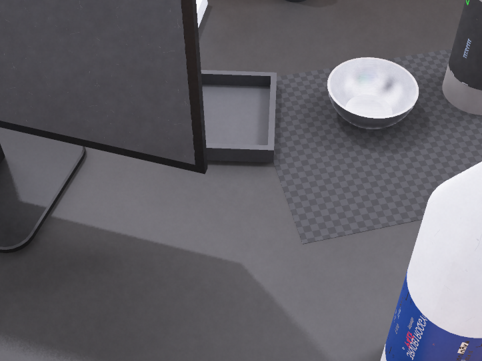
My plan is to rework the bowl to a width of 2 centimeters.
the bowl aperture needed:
10.8 centimeters.
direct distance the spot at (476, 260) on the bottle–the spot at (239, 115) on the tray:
46.9 centimeters.
